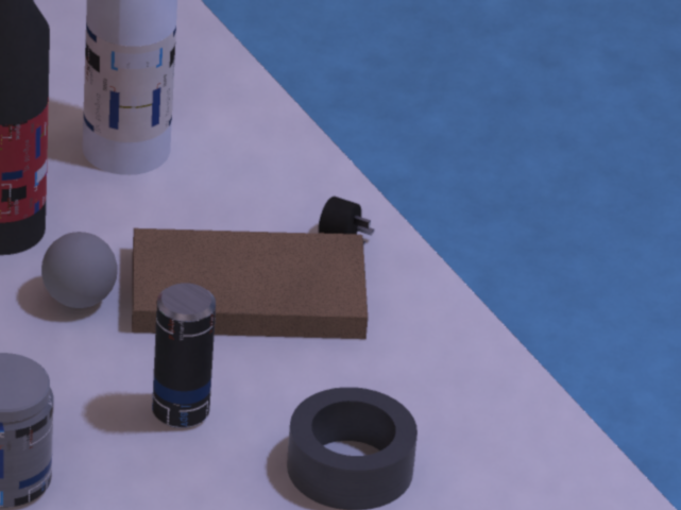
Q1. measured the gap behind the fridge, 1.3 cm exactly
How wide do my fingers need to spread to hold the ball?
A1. Around 7 cm.

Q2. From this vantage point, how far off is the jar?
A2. Around 344 cm.

